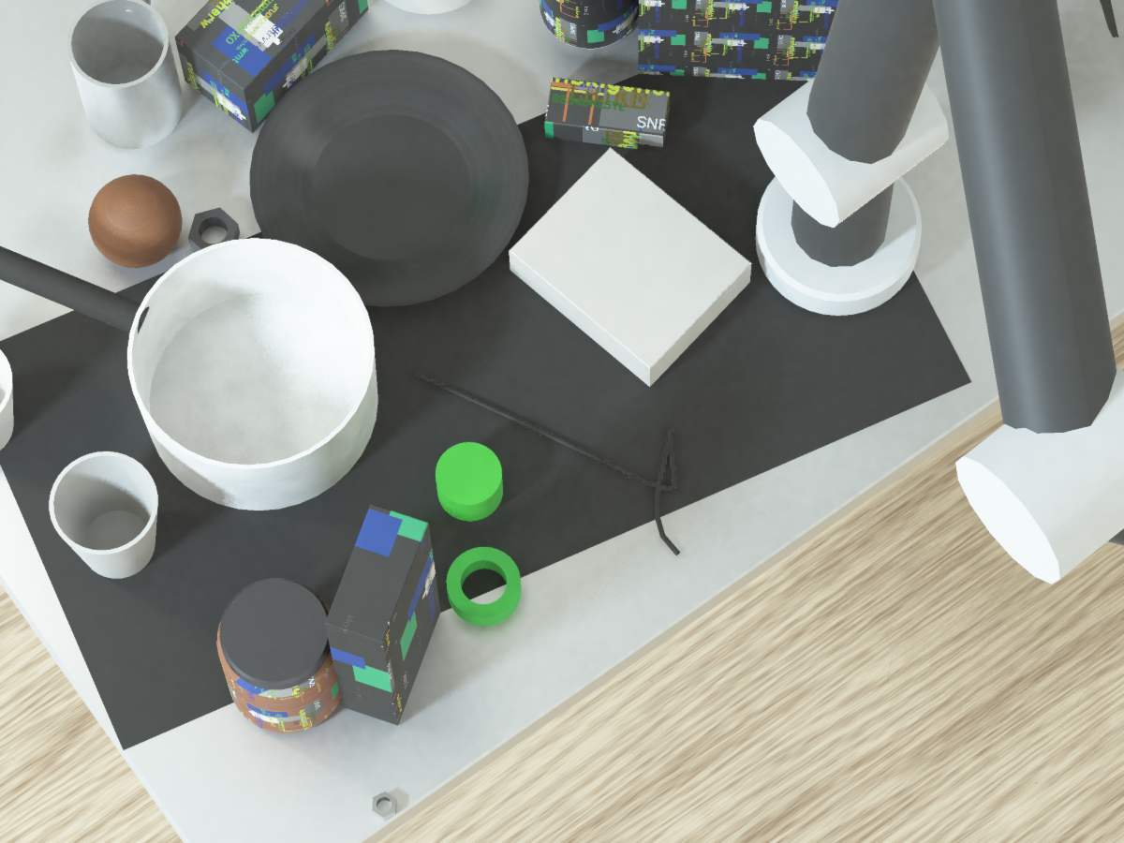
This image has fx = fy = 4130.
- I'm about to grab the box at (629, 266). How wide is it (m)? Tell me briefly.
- Just about 0.14 meters.
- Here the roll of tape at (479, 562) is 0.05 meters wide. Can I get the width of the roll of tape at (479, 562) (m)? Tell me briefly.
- 0.05 meters
